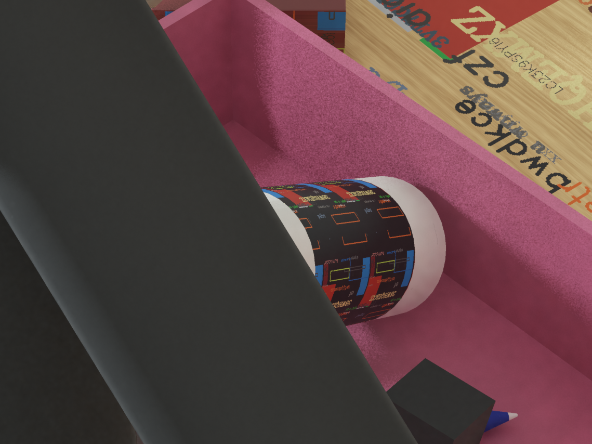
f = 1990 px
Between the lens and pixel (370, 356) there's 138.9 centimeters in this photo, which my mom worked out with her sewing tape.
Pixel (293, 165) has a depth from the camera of 152.1 centimeters.
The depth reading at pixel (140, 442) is 126.1 centimeters.
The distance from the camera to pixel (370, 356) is 138.9 centimeters.
